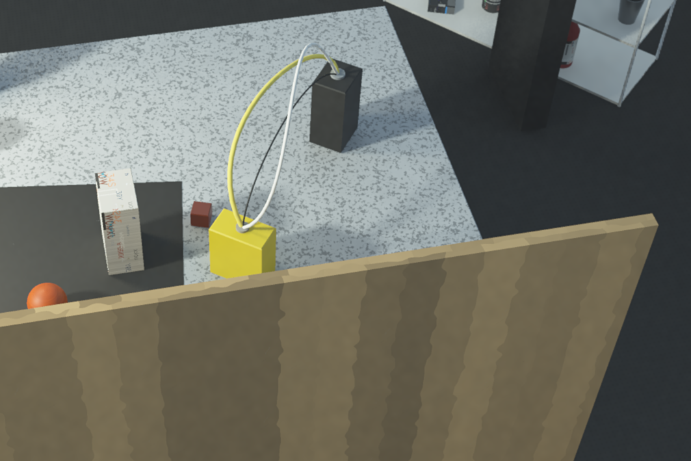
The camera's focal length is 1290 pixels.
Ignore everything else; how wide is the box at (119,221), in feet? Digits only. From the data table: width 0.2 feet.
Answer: 0.2
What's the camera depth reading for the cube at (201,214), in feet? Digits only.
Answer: 7.5
